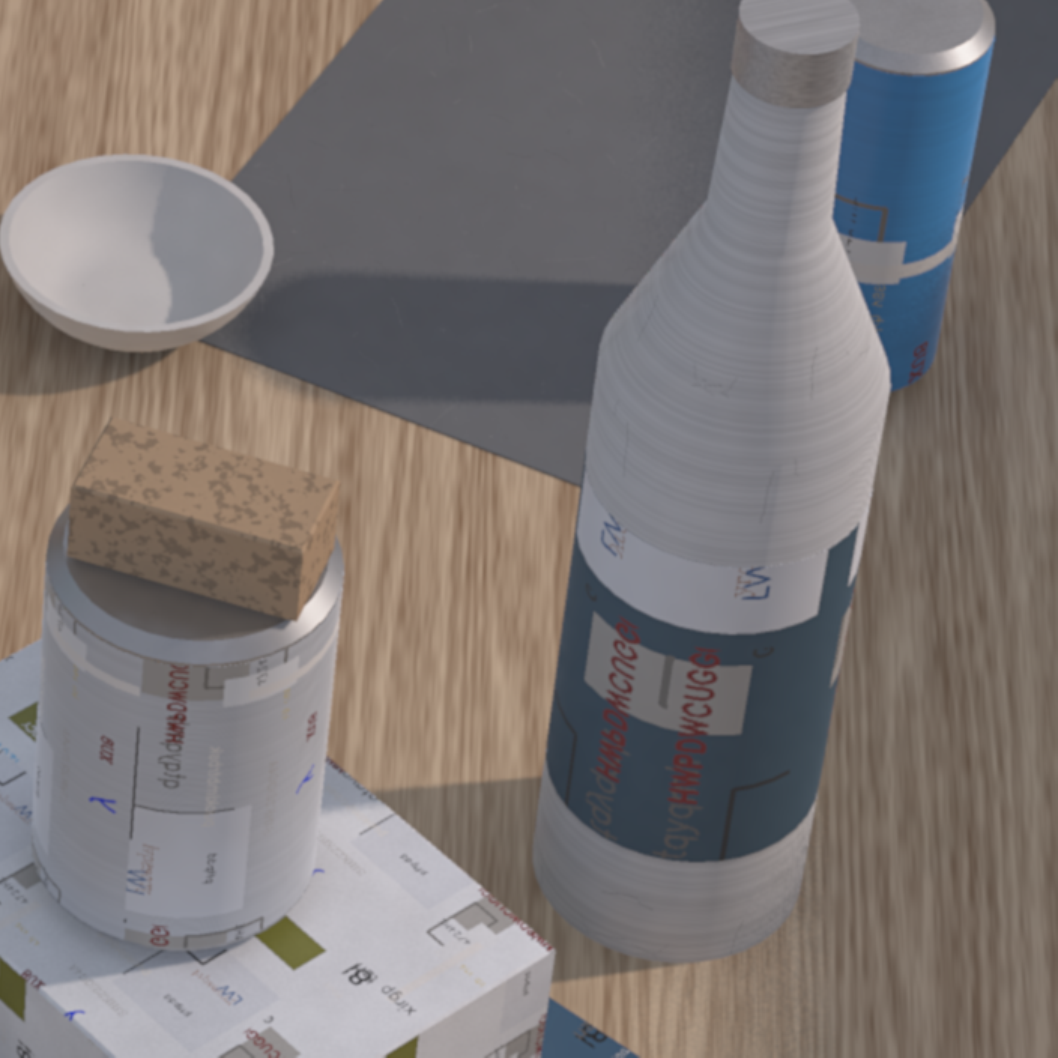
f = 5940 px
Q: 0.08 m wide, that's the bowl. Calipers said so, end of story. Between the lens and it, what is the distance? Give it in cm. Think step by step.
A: Actual span ≈ 8.0 cm, as given
Opposite edges: (2, 253), (272, 253)
Apparent span = 272 − 2 = 270 px
Distance = focal length × actual span / apparent span = 5940 × 8.0 / 270 = 176.0 cm
